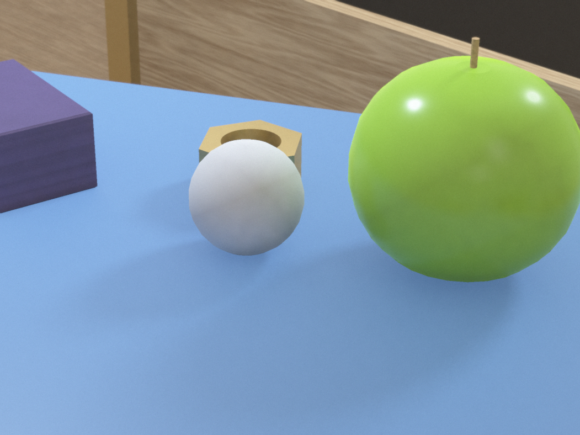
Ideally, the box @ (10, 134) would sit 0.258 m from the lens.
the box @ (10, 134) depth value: 0.491 m
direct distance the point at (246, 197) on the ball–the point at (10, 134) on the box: 0.105 m
